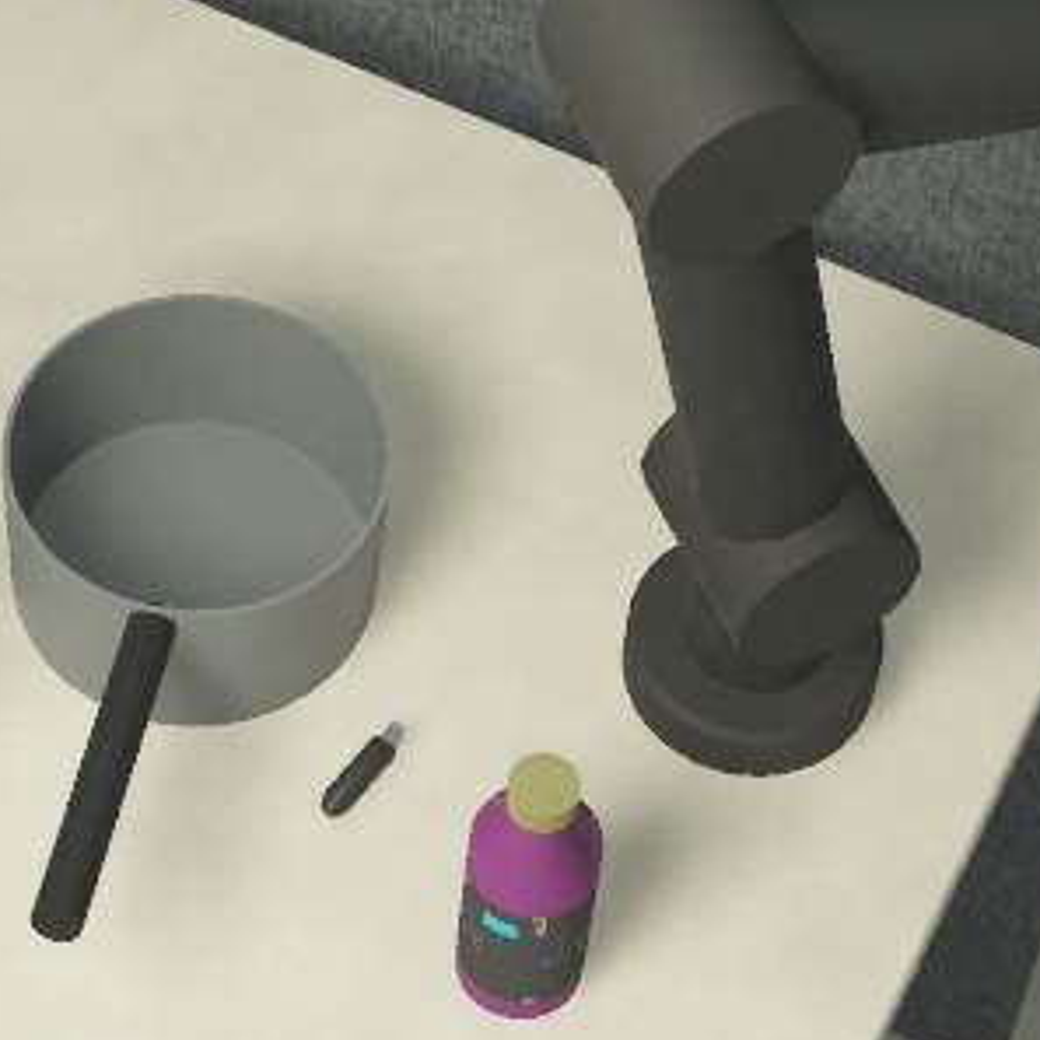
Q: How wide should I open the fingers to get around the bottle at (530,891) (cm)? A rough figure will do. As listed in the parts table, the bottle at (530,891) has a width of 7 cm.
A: The physical width of the bottle at (530,891) comes out to 7 cm.
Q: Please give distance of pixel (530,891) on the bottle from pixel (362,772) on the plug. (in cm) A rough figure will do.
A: The segment joining pixel (530,891) on the bottle and pixel (362,772) on the plug has a length of 22 cm.
